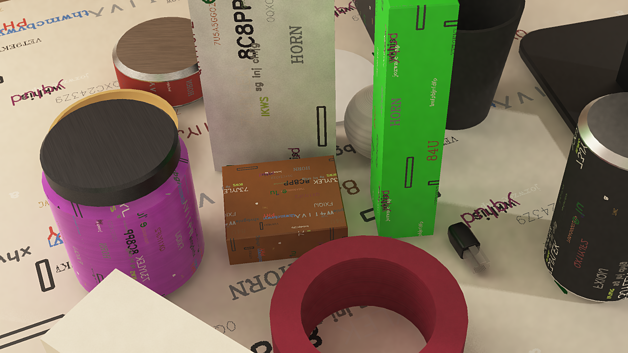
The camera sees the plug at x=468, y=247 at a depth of 54.1 cm.
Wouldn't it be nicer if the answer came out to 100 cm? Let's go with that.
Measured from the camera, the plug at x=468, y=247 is 54.1 cm away.
